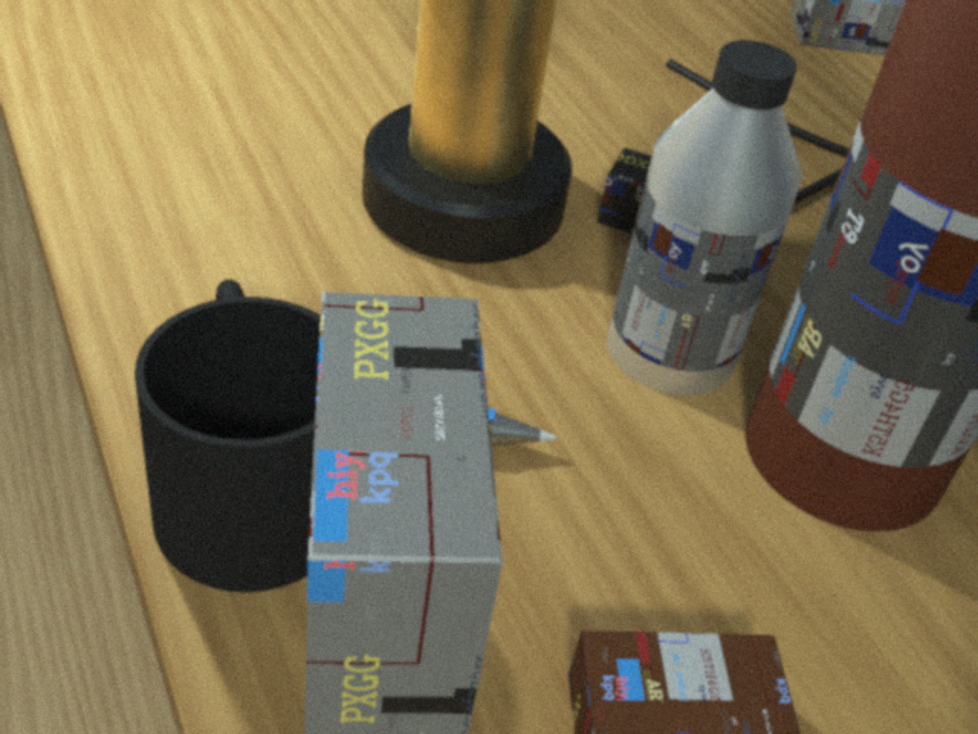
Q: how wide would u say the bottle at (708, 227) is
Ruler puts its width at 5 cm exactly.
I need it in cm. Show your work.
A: Actual span = 5.0 cm (as stated)
No estimate is needed, so the answer is 5.0 cm.
